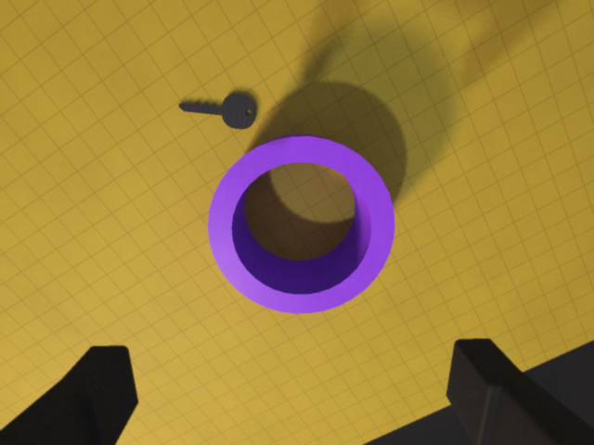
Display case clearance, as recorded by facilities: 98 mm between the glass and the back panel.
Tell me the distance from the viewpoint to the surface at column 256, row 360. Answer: 255 mm
